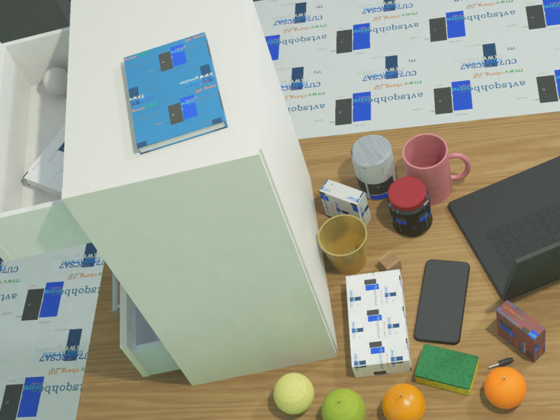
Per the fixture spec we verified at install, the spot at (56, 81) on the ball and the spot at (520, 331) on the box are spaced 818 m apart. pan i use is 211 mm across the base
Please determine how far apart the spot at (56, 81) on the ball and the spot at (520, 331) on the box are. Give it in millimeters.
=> That 818 m doesn't fit this picture. I'd estimate 818 mm.
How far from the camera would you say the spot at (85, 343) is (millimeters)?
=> roughly 2463 mm
